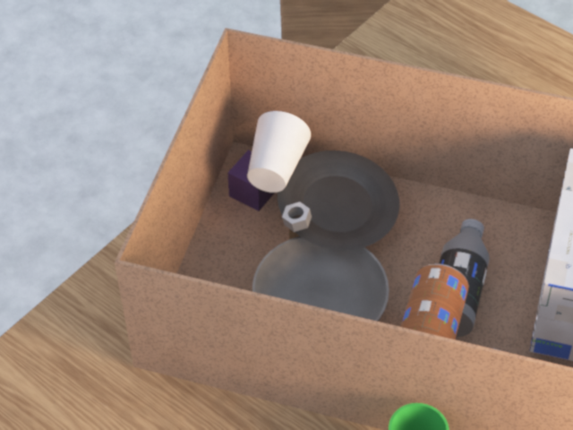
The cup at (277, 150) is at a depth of 1.62 m.
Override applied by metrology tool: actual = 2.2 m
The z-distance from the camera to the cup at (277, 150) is 2.2 m.
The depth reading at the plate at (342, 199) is 2.26 m.
